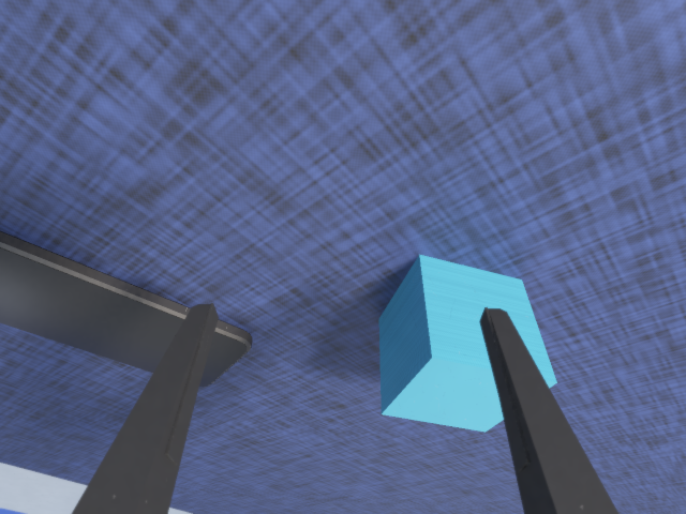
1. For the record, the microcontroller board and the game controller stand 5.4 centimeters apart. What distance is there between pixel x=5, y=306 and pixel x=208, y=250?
12.2 centimeters
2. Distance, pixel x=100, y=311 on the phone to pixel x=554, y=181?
22.5 centimeters
